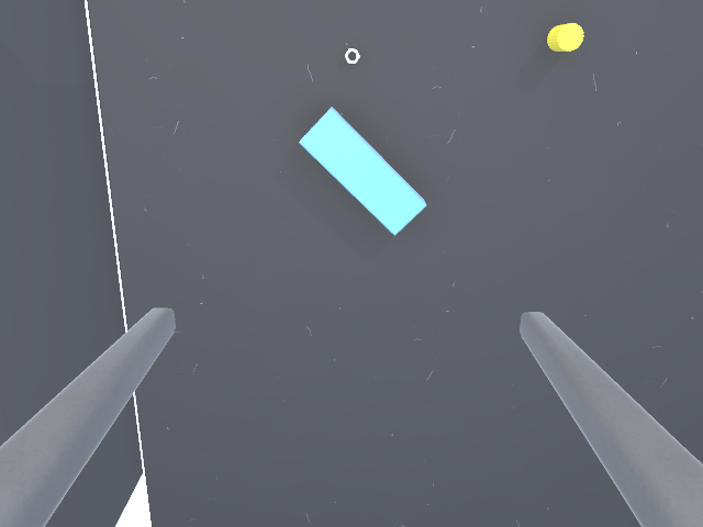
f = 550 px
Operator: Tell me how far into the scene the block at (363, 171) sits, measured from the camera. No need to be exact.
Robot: 0.41 m.
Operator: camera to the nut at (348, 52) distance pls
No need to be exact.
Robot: 0.4 m.
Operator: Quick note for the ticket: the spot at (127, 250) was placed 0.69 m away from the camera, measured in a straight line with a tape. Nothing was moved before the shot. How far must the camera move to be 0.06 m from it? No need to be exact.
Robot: 0.63 m.
